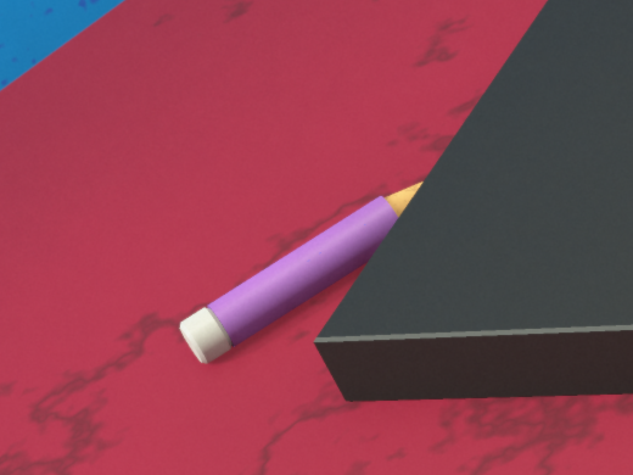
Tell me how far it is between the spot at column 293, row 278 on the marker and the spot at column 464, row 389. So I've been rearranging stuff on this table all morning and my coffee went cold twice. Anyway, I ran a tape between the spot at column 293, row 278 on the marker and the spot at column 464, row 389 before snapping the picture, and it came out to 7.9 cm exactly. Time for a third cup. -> 7.9 cm
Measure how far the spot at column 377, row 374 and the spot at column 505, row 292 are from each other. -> Approx. 4 cm
